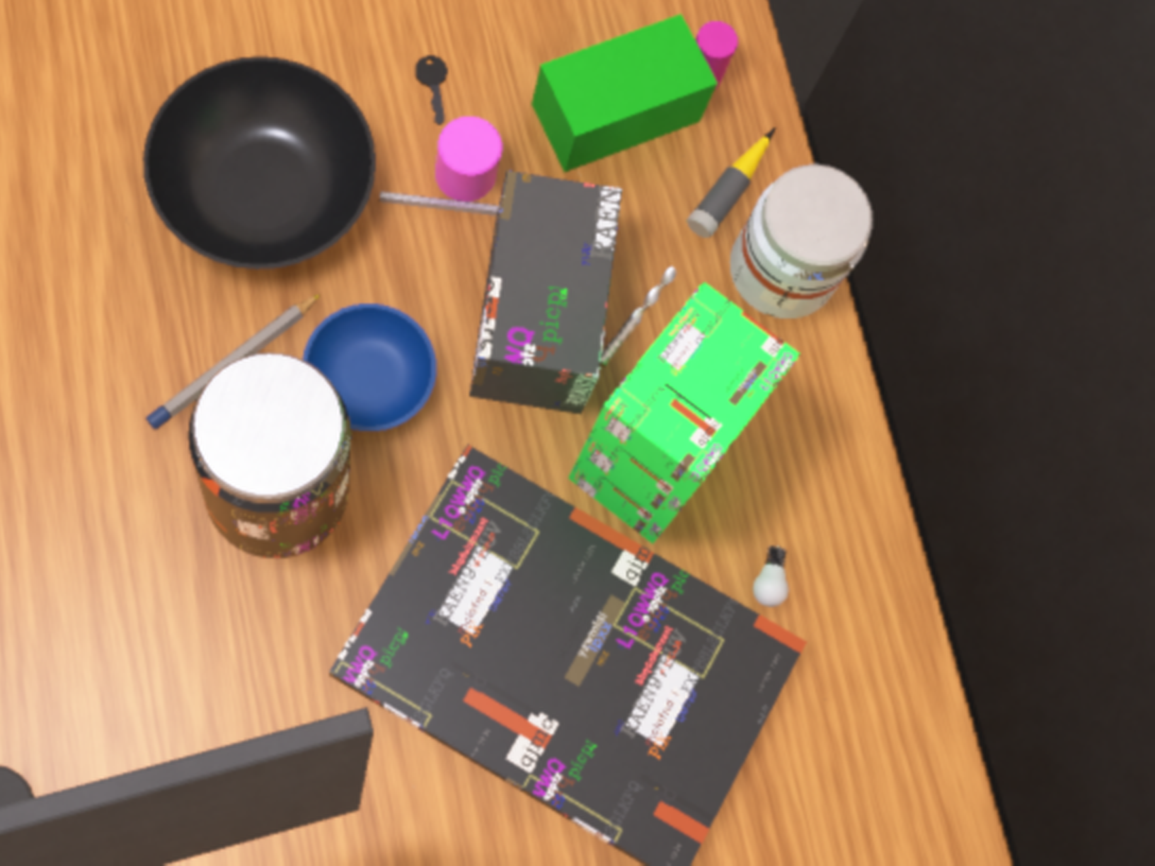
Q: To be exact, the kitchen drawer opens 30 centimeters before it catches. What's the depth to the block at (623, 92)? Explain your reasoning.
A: True size ≈ 7.3 cm
Edge pixels: (604, 40), (643, 144)
Size in pixels = √((643 - 604)² + (144 - 40)²) = 111 px
Focal length ≈ 1810 px
Distance = focal length · true size / size in pixels = 1810 · 7.3 / 111 = 119.0 cm
